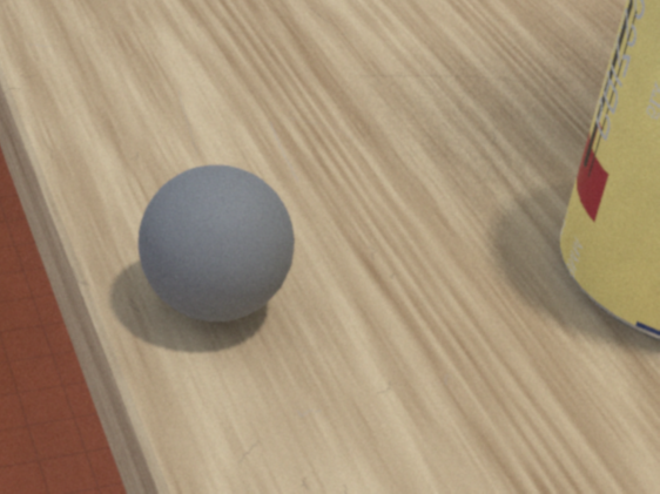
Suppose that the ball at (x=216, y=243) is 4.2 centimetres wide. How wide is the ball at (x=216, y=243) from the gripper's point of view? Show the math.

Real size = 4.2 cm (from the question)
So the width is 4.2 cm.
